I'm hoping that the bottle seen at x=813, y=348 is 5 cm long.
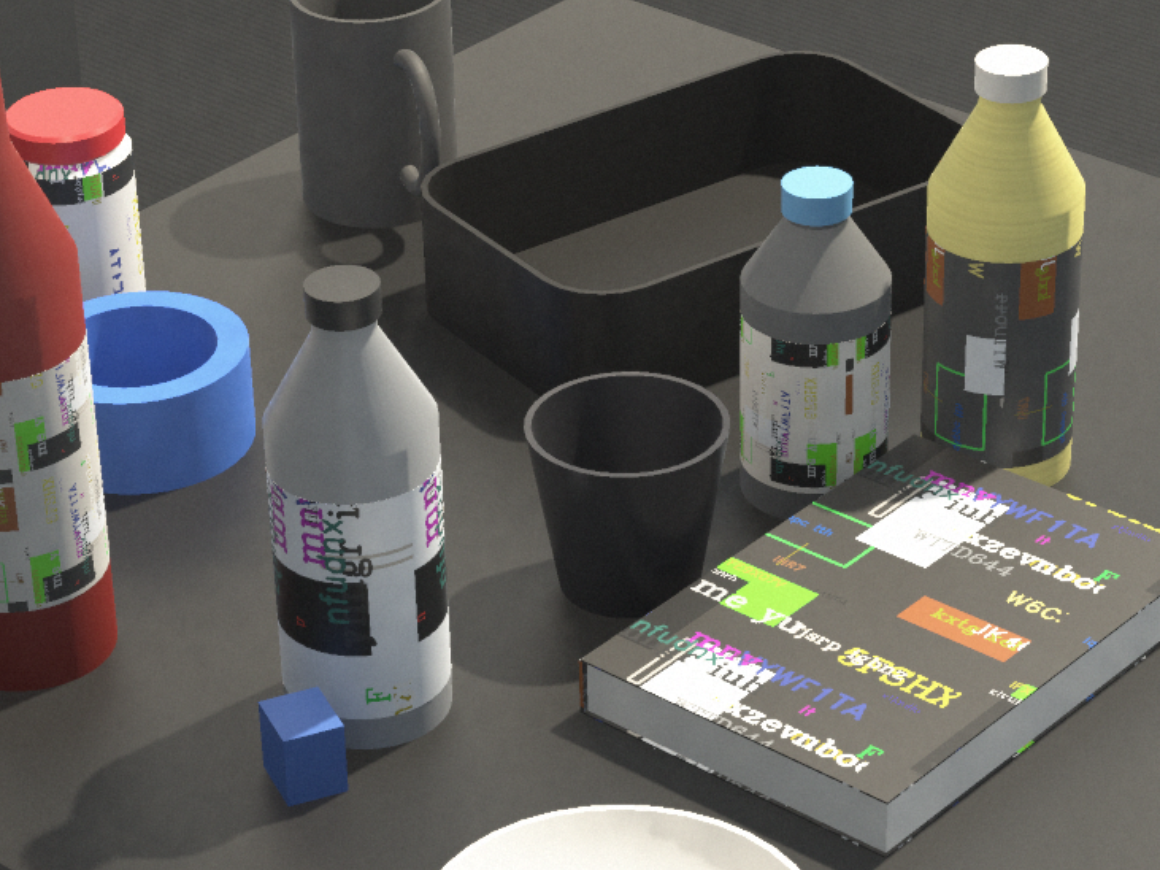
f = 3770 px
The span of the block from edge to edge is 3 cm.
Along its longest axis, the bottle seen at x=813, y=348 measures 15 cm.
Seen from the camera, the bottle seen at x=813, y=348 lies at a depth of 161 cm.
